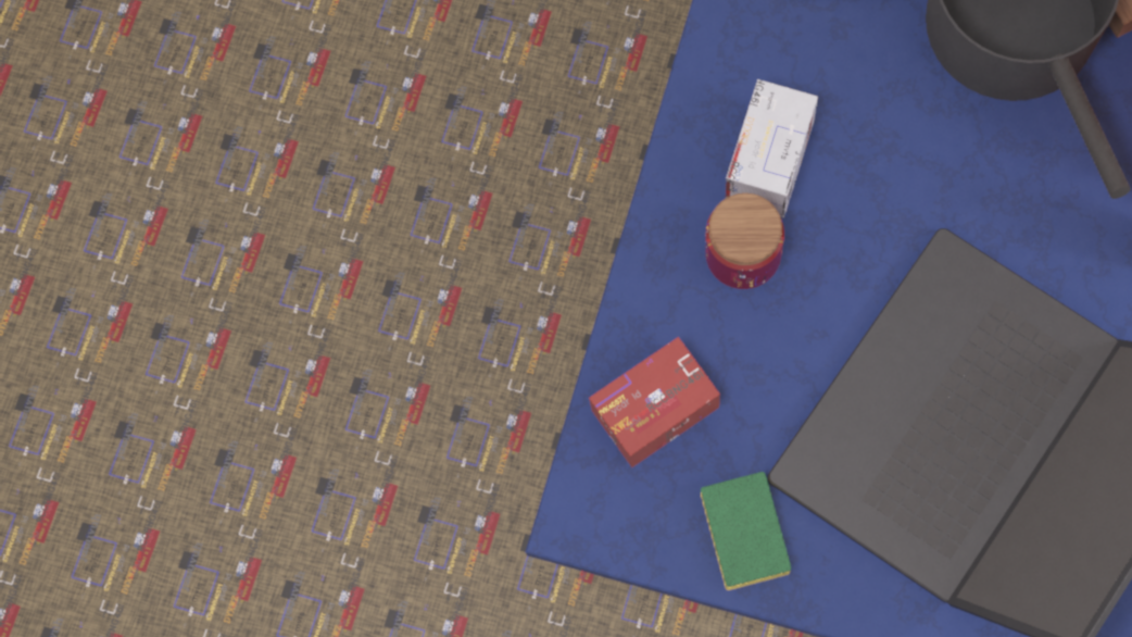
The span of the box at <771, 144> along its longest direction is 0.12 meters.
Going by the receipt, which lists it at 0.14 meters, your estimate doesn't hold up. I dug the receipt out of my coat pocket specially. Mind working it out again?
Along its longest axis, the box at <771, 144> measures 0.14 meters.
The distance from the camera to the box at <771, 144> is 2.29 meters.
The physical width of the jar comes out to 0.09 meters.
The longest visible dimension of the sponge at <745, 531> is 0.12 meters.
